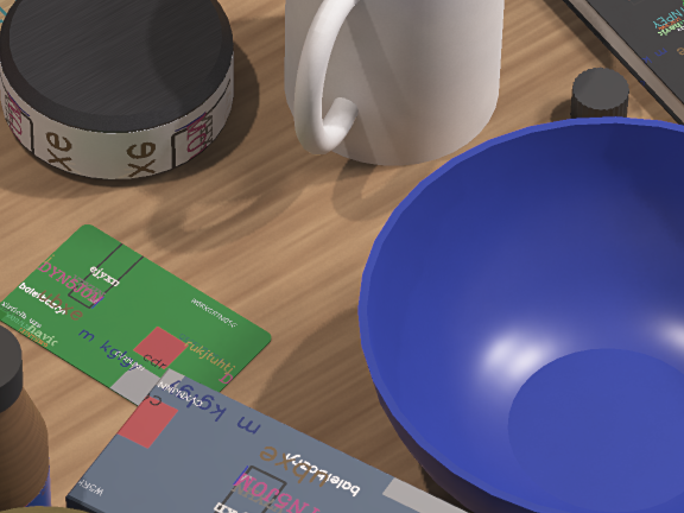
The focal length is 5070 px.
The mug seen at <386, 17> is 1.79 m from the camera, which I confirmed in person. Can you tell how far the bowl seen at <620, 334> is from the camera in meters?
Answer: About 1.8 m.
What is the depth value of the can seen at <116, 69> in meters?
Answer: About 1.83 m.
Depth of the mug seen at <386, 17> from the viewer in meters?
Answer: 1.79 m.
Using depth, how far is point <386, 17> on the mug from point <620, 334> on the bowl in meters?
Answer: About 0.14 m.
